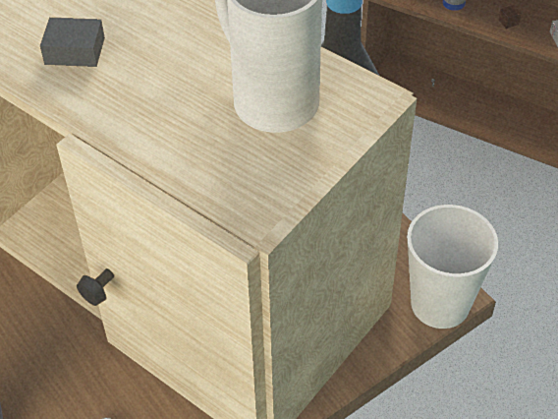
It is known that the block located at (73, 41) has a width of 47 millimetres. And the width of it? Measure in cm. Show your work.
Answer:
Actual size = 4.7 cm (as stated)
Answer: 4.7 cm
